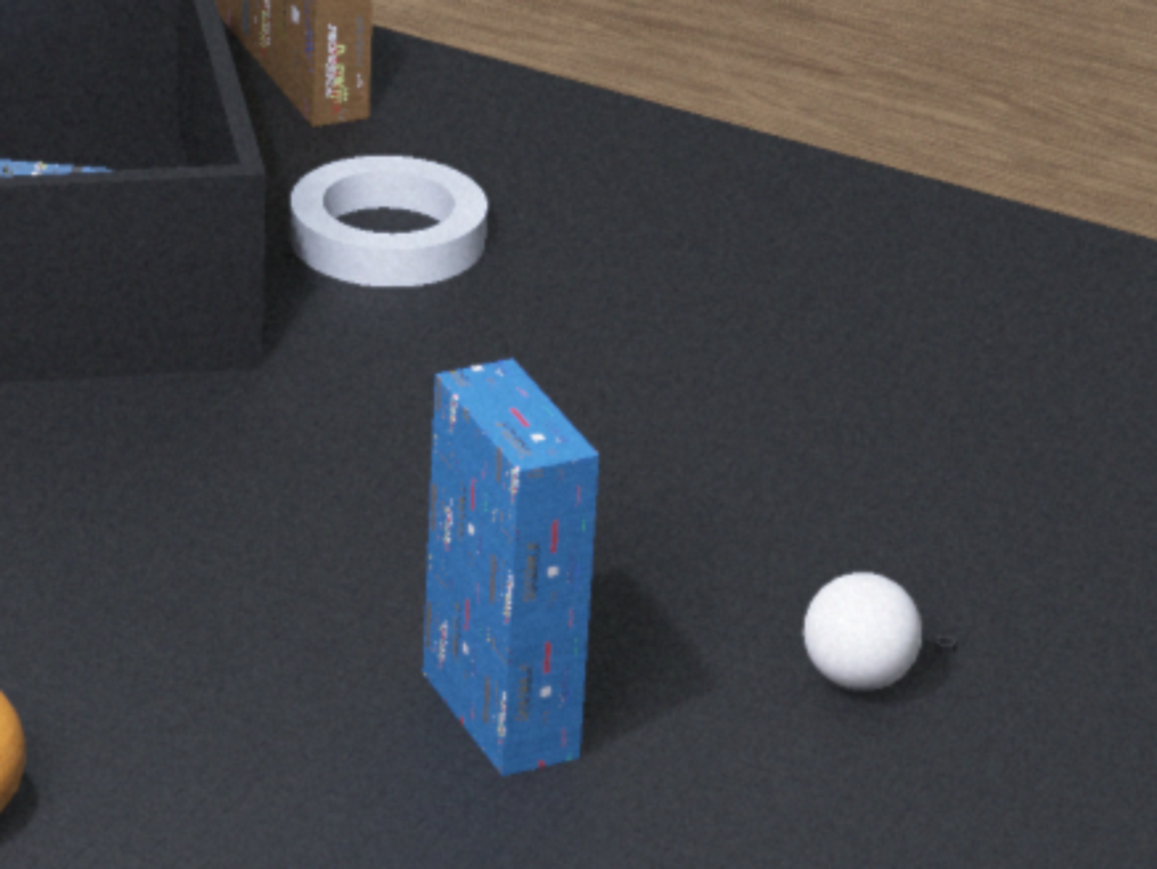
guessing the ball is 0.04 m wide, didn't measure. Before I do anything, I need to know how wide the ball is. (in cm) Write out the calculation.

Depth ~ 213.8 cm
Edges: (806, 631), (920, 631)
Apparent size = 920 - 806 = 114 px
Focal length ~ 4450 px
Physical size = depth * apparent size / focal length = 213.8 * 114 / 4450 = 5.5 cm
